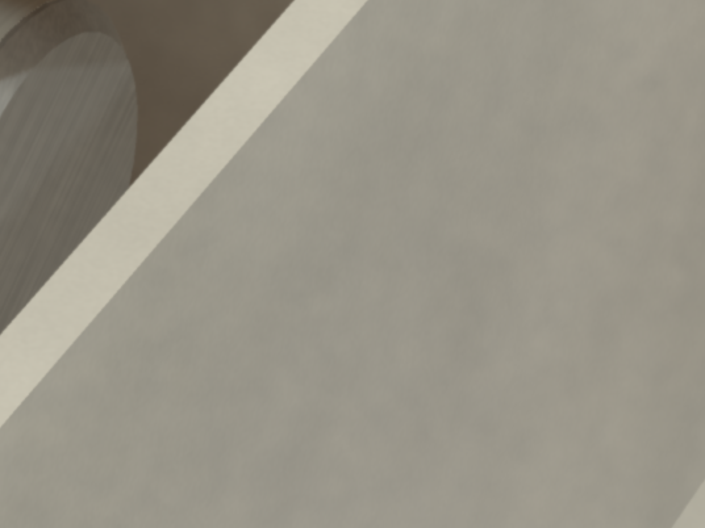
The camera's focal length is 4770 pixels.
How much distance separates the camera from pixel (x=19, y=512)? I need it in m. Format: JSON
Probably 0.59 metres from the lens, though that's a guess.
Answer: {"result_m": 0.501}
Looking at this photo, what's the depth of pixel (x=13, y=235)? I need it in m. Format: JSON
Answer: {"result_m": 0.719}
